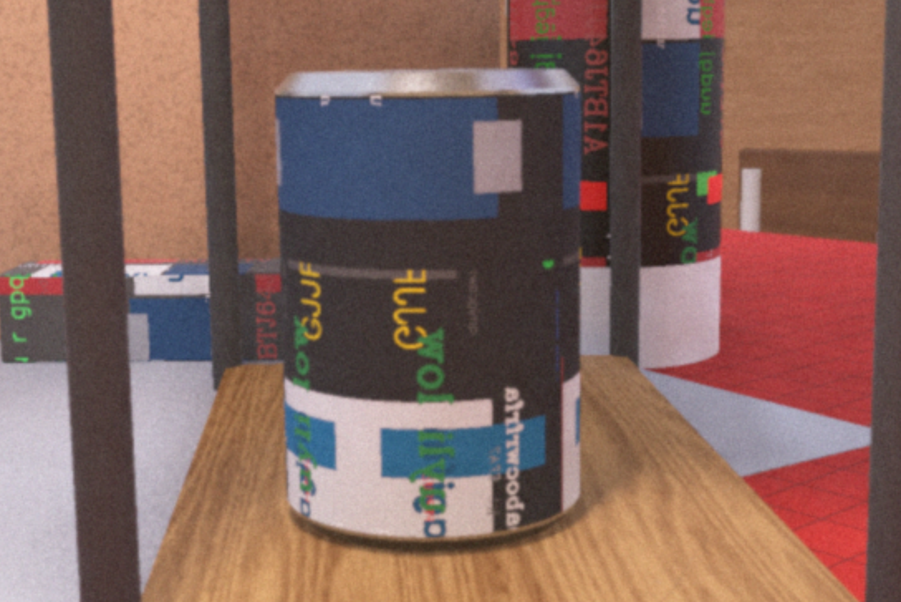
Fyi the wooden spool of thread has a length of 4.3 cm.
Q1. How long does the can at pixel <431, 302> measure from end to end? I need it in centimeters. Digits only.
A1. 10.9

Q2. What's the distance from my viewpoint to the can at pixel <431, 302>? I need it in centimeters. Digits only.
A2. 31.7

